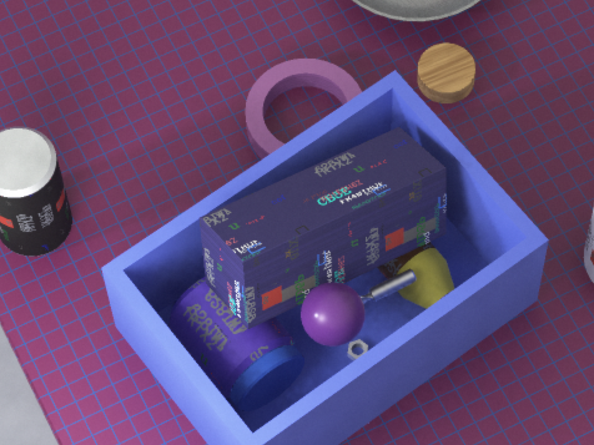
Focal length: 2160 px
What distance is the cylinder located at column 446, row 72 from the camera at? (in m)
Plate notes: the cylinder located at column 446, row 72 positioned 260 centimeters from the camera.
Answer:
2.6 m.
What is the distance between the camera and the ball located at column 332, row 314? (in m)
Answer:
2.32 m.
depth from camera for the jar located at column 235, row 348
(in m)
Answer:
2.37 m.
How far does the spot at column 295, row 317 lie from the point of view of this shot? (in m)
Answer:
2.49 m.
